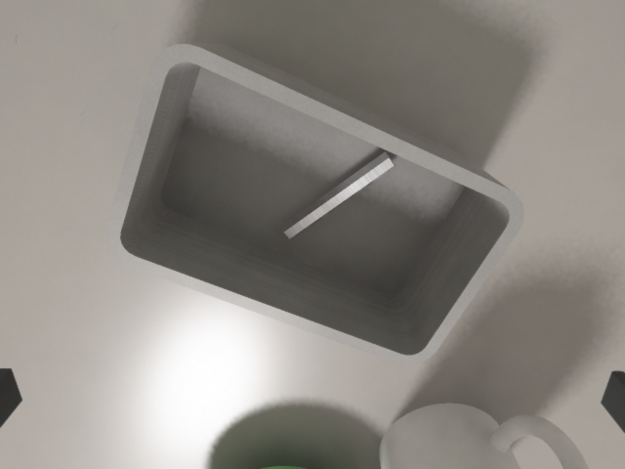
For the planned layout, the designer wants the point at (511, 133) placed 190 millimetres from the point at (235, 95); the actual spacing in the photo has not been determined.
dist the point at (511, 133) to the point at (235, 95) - 122 millimetres
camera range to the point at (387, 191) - 202 millimetres
